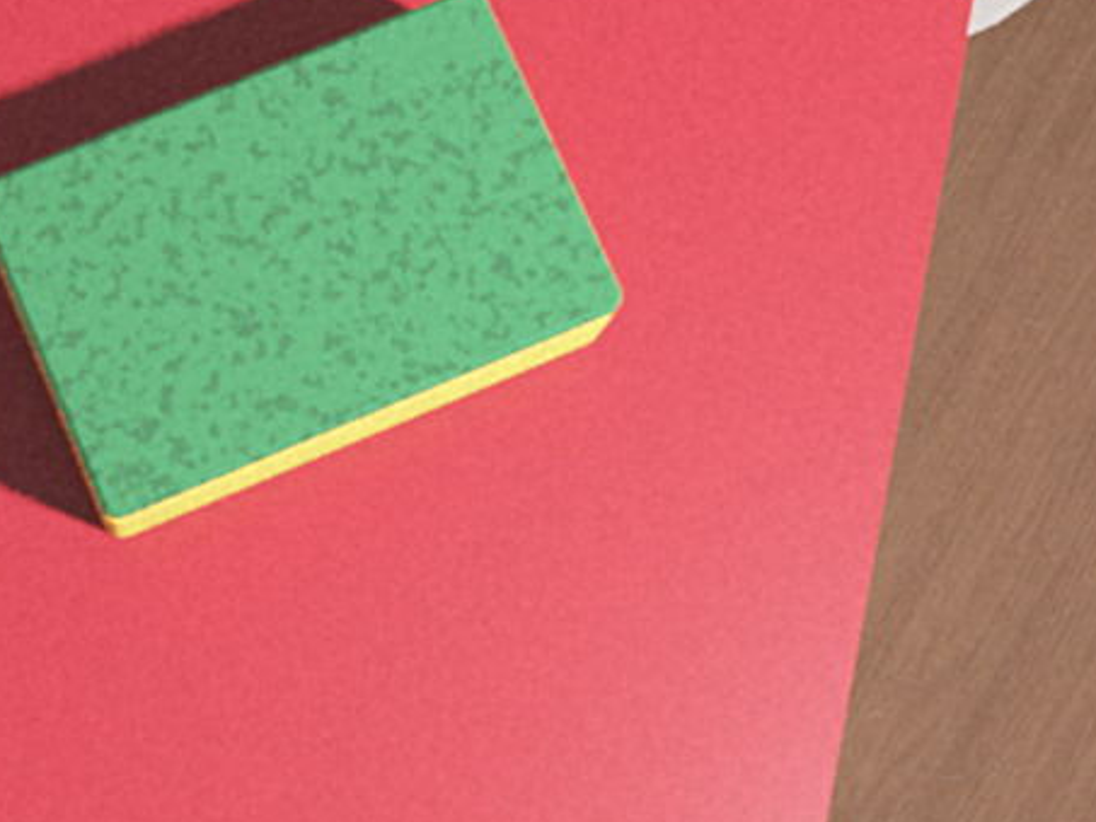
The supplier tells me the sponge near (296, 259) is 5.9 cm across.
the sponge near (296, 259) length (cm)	8.8
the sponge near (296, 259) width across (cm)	5.9
